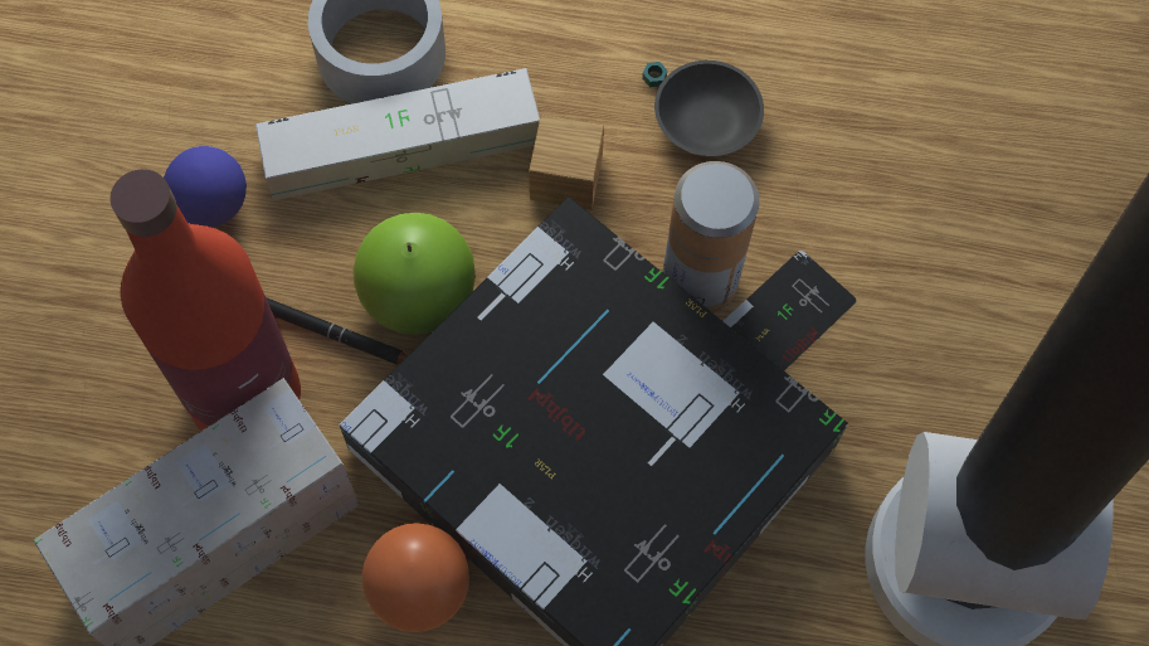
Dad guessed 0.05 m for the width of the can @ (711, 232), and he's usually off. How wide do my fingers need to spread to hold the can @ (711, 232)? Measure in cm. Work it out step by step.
Distance from the camera ≈ 101.0 cm
Endpoints: (670, 224), (747, 245)
Size in the image = √((747 − 670)² + (245 − 224)²) = 80 px
Focal length ≈ 1620 px
True size = distance from the camera × size in the image ÷ focal length = 101.0 × 80 ÷ 1620 = 5.0 cm
